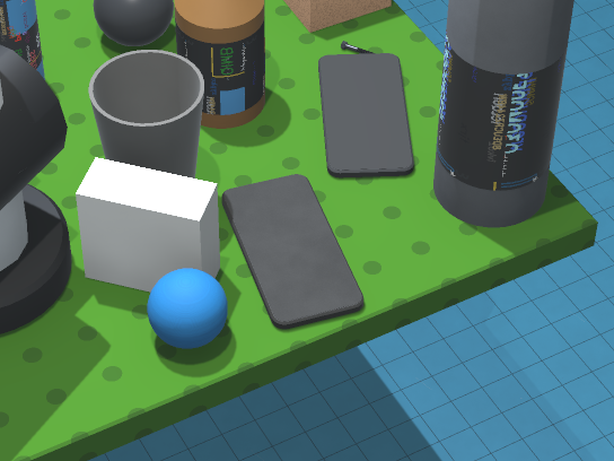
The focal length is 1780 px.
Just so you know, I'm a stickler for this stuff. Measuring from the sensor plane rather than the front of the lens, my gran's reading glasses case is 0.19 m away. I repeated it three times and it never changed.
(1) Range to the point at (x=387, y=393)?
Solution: 2.27 m
